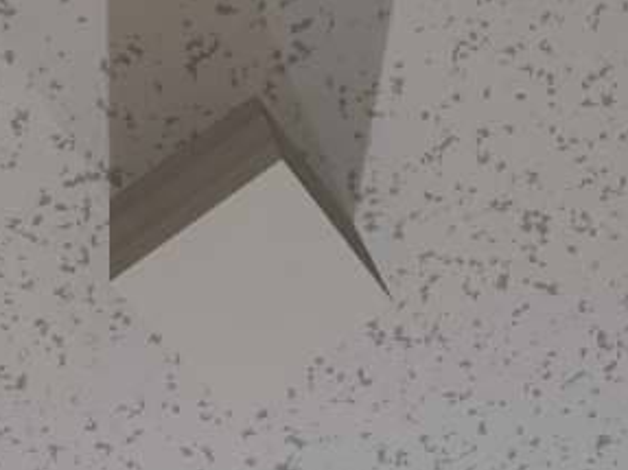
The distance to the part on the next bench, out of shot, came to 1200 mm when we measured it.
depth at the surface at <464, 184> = 272 mm
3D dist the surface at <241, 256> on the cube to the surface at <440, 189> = 73 mm
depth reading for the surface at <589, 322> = 299 mm
